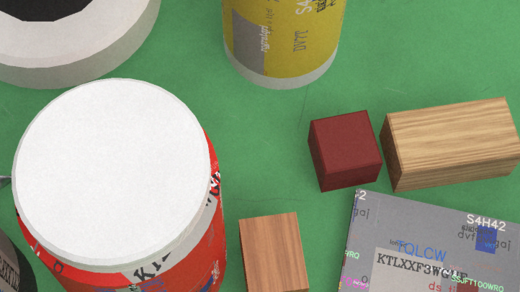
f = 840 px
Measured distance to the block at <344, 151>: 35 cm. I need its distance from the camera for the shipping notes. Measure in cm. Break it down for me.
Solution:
Depth = 35.0 cm (from the question)
There's nothing to calculate: the depth is 35.0 cm.
